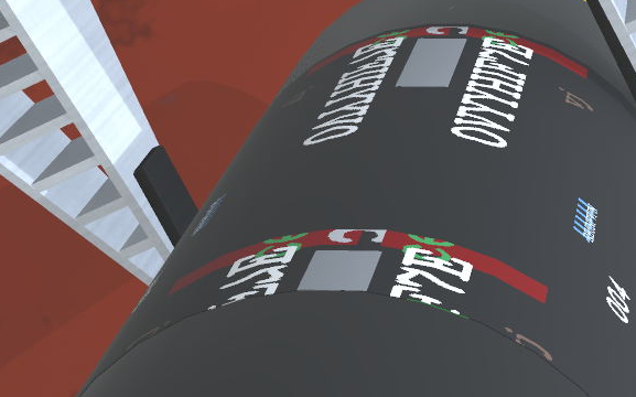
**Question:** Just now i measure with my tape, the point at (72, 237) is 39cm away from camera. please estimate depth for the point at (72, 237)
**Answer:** 39cm

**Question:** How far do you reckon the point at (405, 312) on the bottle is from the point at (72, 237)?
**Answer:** 24cm

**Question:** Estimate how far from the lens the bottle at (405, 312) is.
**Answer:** 16cm

